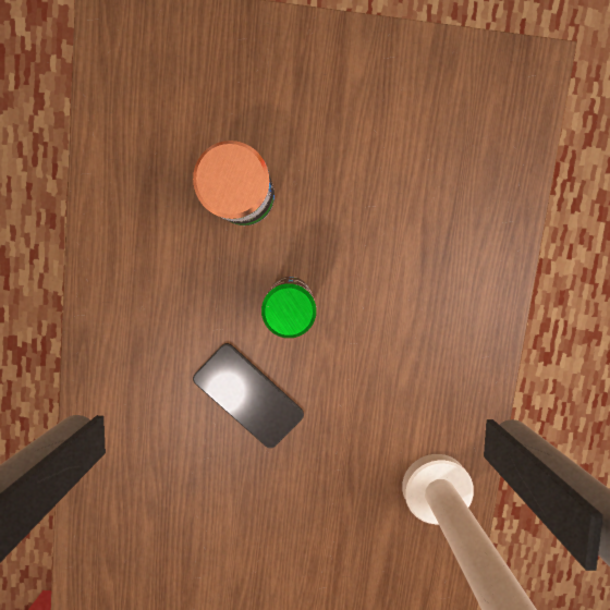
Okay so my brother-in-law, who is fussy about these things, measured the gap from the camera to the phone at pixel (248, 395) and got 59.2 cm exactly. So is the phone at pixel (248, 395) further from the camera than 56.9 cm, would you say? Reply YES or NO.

YES.

